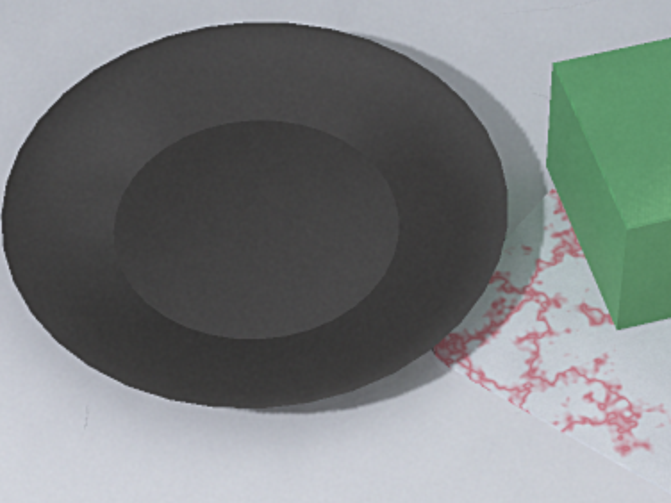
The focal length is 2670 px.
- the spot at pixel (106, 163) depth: 1.043 m
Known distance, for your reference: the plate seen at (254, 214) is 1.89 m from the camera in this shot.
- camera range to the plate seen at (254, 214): 1.89 m
